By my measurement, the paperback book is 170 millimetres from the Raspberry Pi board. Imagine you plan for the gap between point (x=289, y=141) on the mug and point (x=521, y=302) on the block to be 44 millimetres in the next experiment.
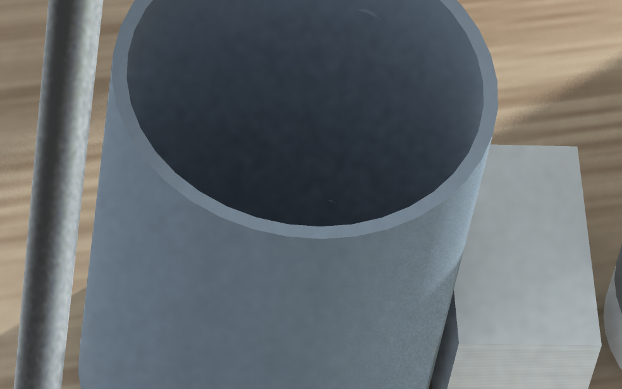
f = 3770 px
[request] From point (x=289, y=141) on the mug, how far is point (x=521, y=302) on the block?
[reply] 64 millimetres
